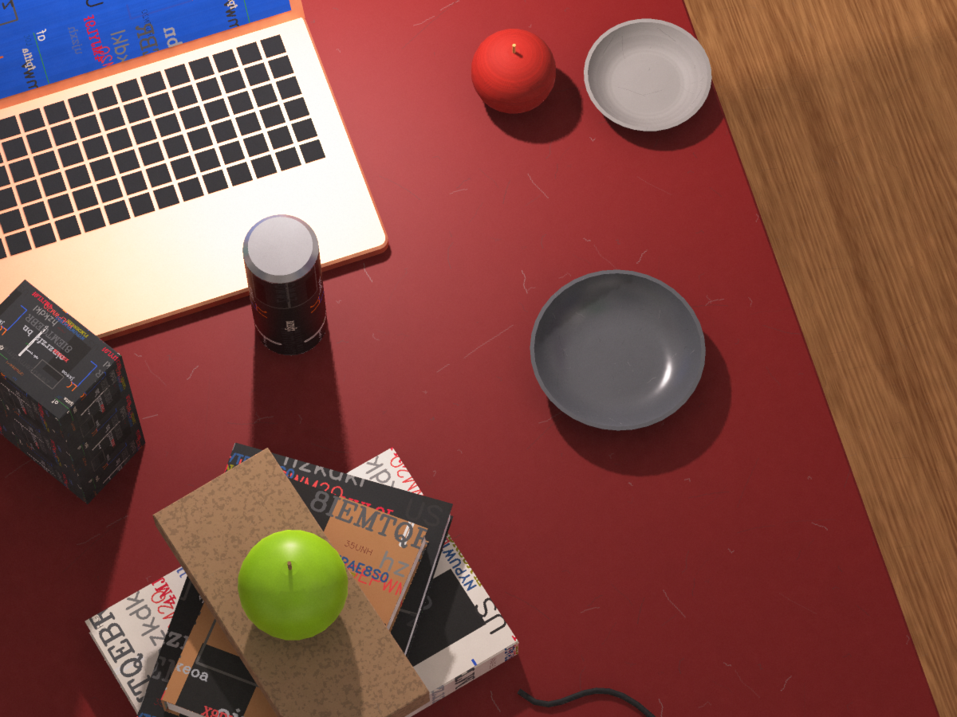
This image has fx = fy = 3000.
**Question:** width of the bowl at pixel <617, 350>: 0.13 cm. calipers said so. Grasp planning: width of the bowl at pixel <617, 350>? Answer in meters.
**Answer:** Roughly 0.13 m. The 0.13 cm figure must have the wrong number or unit.

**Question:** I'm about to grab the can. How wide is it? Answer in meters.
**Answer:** 0.05 m.

